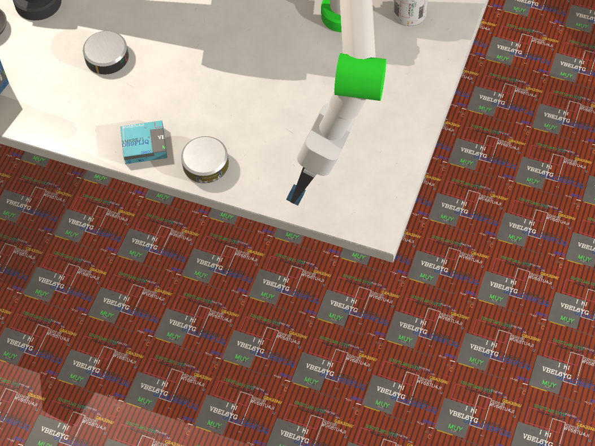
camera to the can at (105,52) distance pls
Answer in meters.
Around 2.41 meters.
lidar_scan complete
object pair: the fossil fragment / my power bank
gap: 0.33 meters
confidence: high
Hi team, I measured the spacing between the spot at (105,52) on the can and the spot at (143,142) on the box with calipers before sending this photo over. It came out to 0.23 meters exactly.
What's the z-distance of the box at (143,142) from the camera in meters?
Around 2.46 meters.
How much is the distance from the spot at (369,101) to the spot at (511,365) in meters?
Around 0.79 meters.
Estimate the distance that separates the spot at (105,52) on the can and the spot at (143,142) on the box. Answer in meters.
0.23 meters.
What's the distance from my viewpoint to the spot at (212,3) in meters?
Around 2.66 meters.
